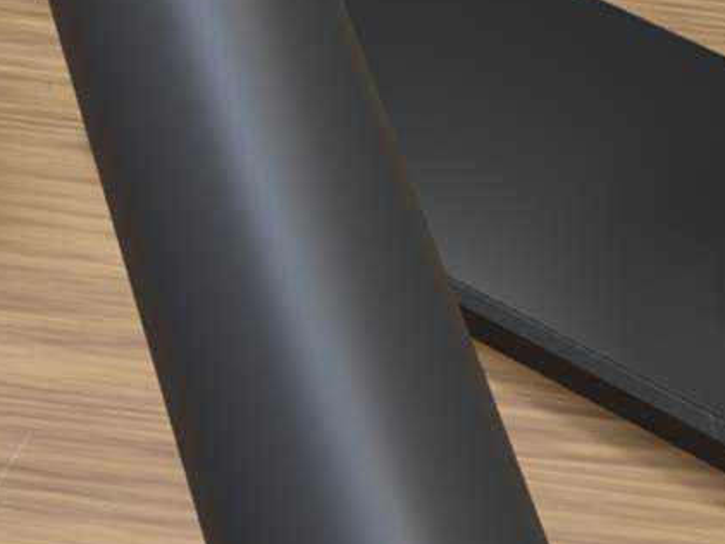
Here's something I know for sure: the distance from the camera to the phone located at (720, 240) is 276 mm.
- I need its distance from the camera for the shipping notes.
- 276 mm
